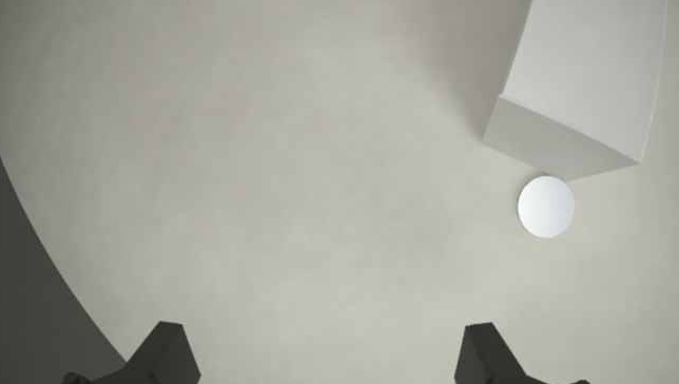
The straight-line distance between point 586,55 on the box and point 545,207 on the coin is 73 millimeters.
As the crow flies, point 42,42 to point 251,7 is 335 millimeters.
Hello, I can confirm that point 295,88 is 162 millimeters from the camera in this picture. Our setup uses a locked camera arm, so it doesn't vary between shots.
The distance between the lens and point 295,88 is 162 millimeters.
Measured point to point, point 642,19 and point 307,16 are 148 millimeters apart.
